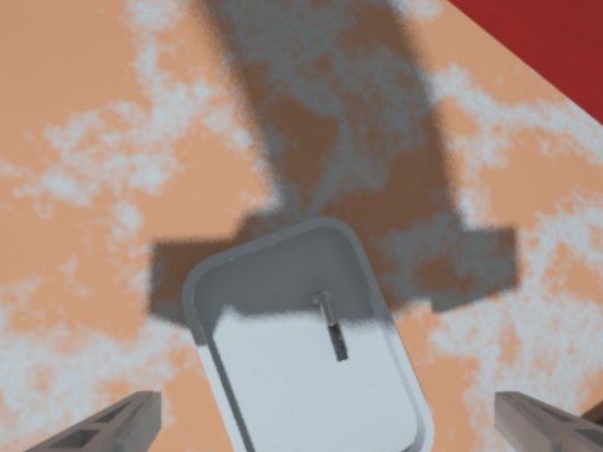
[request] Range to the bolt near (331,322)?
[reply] About 0.161 m.
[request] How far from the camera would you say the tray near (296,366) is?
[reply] About 0.162 m.
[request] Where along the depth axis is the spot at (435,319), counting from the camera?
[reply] About 0.18 m.
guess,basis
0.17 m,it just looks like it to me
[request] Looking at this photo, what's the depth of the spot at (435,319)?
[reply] About 0.18 m.
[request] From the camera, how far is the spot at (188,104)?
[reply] About 0.173 m.
